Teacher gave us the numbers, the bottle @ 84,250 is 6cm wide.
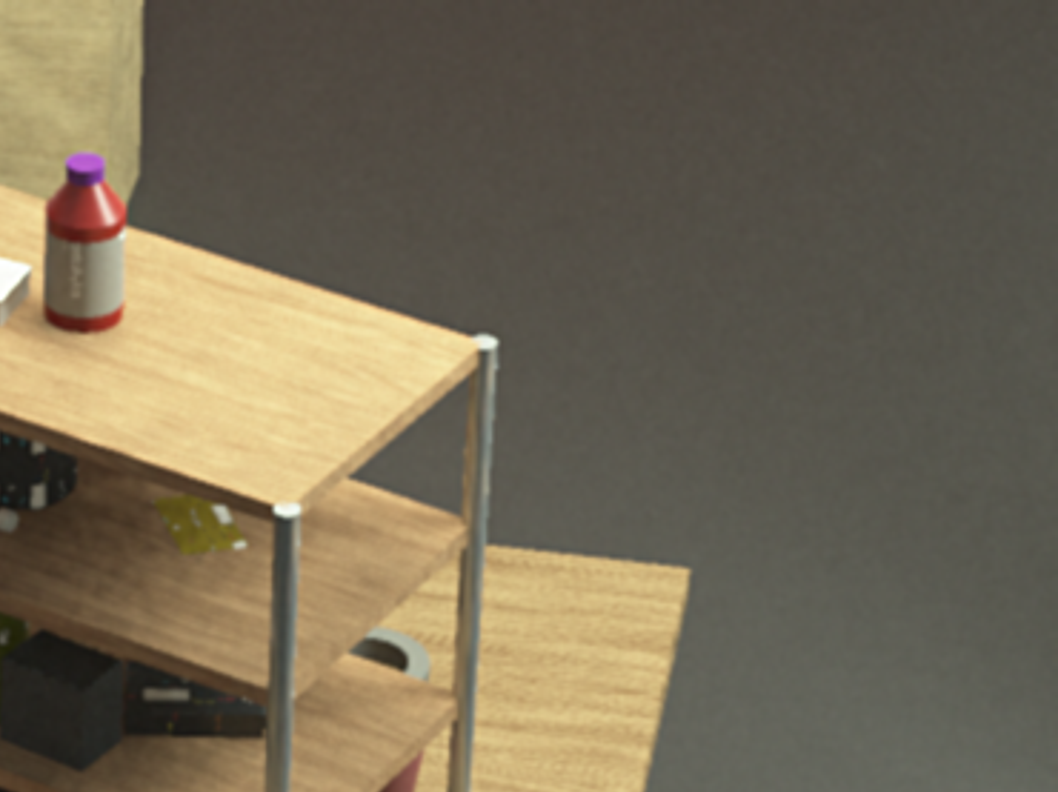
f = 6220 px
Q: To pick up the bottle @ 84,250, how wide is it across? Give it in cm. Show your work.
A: Physical size = 6.0 cm (given)
There's nothing to calculate: the width is 6.0 cm.
